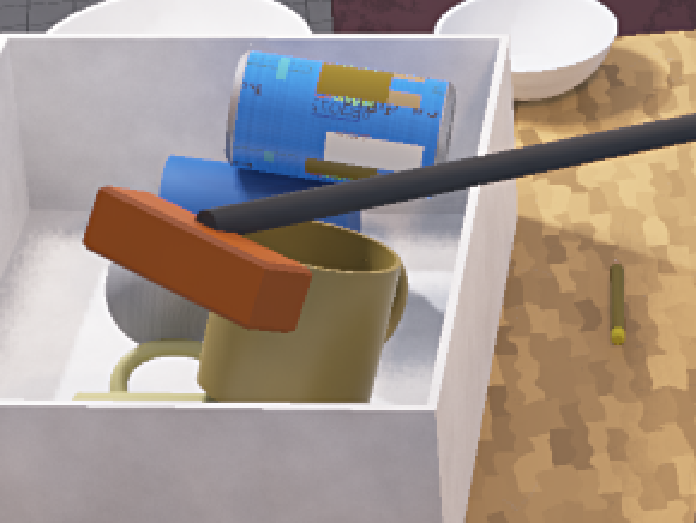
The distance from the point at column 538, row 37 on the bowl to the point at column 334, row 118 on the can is 0.4 metres.
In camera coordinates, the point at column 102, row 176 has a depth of 2.1 metres.
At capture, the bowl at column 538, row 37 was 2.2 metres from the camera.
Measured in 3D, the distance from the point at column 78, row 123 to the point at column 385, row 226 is 0.2 metres.
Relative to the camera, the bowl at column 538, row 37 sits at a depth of 2.2 metres.
